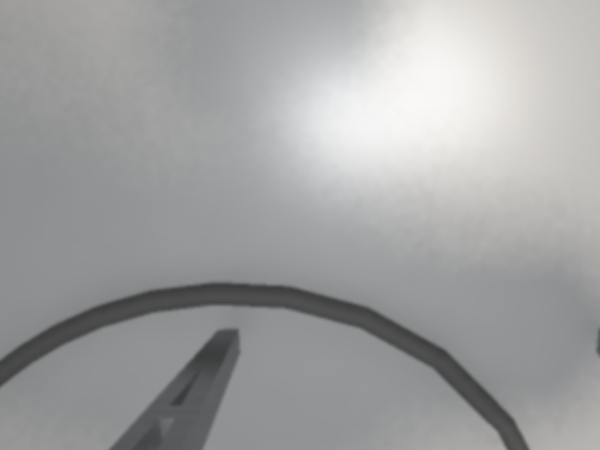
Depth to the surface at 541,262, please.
about 107 mm
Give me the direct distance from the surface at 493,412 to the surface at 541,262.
about 33 mm
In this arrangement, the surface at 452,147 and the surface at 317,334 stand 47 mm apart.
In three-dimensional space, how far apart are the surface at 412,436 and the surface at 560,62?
about 83 mm
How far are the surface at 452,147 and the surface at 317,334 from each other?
47 mm
